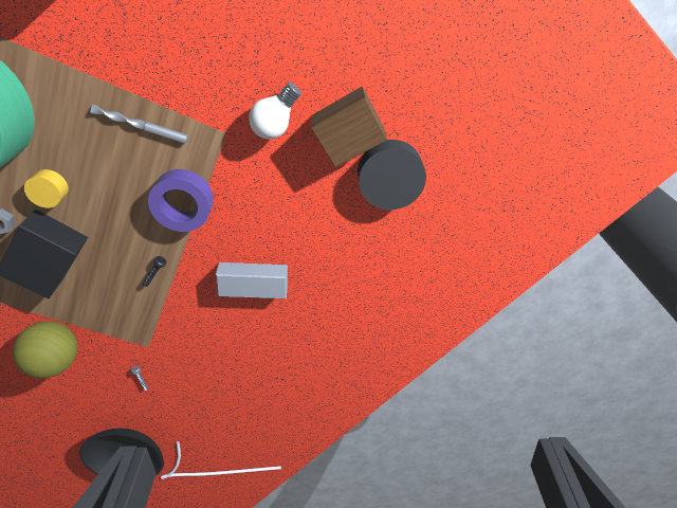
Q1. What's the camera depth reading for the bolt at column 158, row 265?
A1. ~18.3 in

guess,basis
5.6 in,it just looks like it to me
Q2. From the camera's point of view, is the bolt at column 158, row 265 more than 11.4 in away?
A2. yes

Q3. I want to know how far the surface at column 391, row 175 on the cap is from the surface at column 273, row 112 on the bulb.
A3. ~4.3 in

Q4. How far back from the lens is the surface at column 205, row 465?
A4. ~26 in

